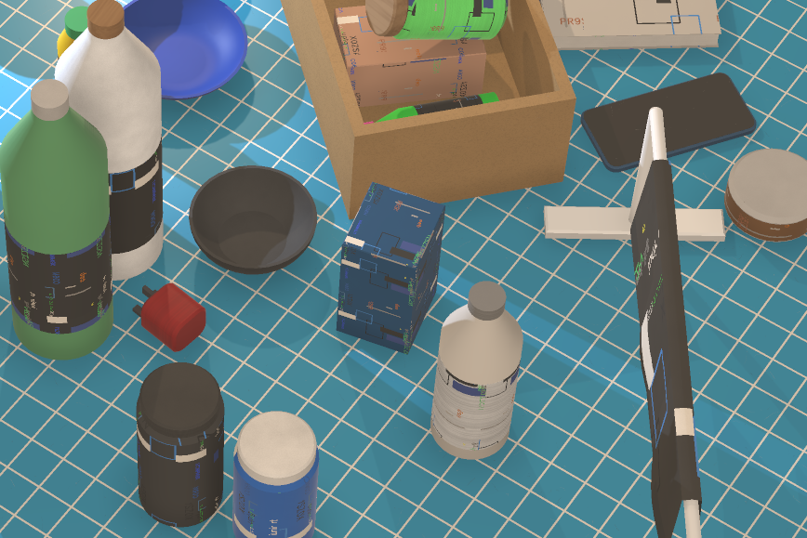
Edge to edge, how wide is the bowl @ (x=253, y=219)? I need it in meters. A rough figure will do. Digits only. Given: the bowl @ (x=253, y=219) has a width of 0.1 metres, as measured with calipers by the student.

0.1

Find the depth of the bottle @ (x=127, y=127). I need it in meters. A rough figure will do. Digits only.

2.2

